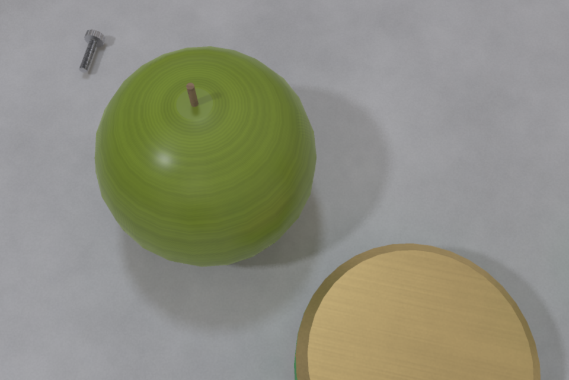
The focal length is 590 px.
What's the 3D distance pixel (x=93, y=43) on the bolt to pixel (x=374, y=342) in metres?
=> ~0.197 m
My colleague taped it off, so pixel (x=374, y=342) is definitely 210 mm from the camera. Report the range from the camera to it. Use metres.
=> 0.21 m
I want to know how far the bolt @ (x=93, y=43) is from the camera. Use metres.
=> ~0.298 m
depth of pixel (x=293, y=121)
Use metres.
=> ~0.212 m
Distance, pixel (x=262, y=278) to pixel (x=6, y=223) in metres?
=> ~0.118 m
